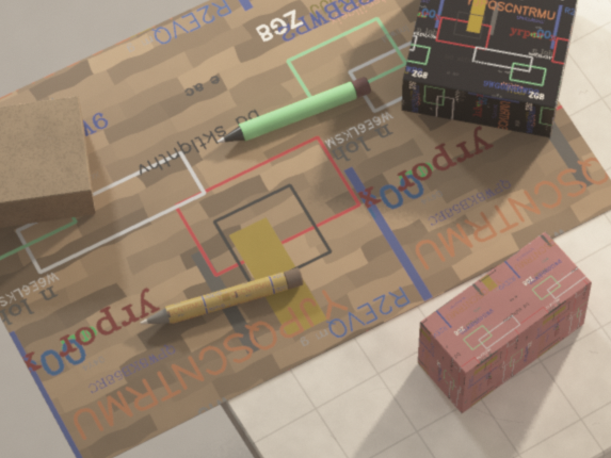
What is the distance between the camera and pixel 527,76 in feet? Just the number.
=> 7.1
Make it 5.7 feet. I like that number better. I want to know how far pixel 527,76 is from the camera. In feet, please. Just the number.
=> 7.1
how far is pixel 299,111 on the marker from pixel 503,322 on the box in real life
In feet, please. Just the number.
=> 0.9
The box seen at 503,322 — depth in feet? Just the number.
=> 6.7
